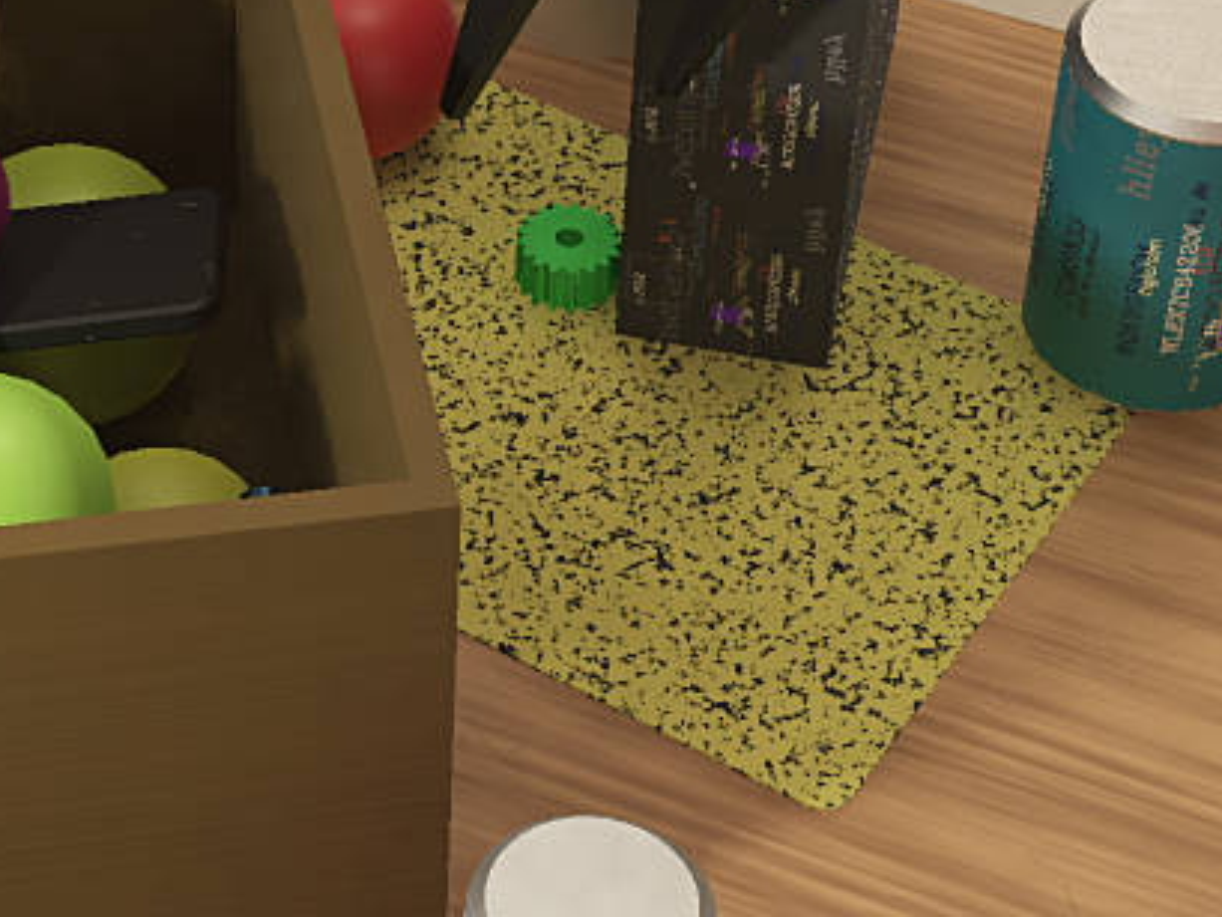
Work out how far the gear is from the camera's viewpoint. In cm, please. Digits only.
113.1
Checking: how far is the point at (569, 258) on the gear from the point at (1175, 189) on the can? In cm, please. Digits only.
18.2
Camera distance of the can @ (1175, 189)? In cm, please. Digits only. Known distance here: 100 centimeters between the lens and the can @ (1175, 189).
100
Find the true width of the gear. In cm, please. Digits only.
3
